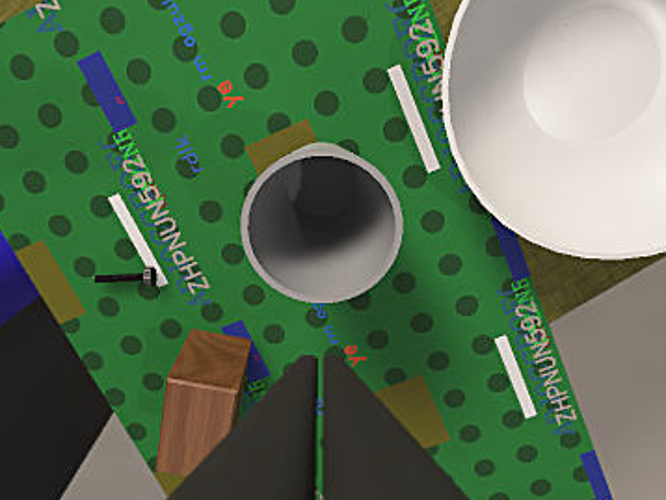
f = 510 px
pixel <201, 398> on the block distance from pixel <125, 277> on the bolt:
0.09 meters
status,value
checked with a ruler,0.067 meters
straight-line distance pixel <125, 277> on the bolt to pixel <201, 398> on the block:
0.067 meters
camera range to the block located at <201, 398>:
0.209 meters
